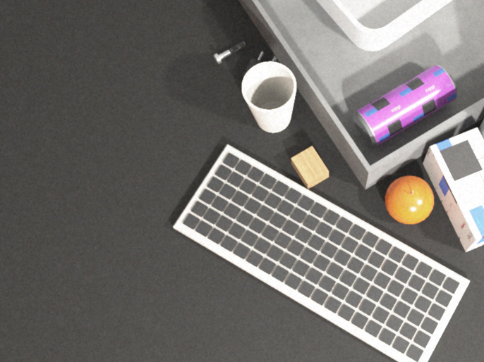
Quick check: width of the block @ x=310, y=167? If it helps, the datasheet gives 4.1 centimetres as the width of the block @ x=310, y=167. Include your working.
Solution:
True span ≈ 4.1 cm (given)
There's nothing to calculate: the width is 4.1 cm.
